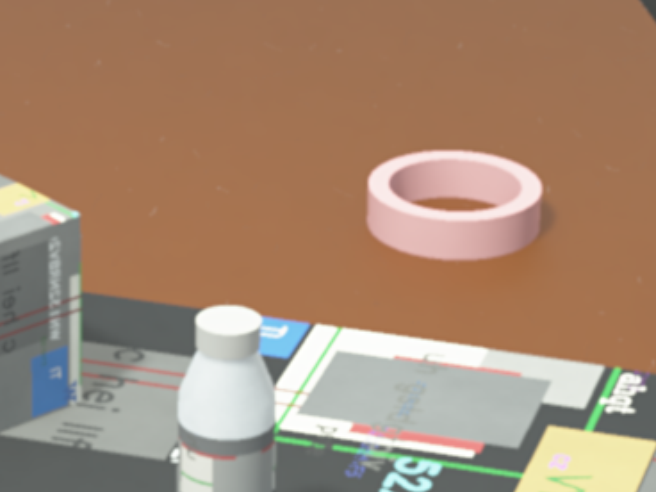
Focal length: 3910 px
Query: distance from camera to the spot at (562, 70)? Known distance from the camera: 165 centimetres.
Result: That's 165 centimetres.
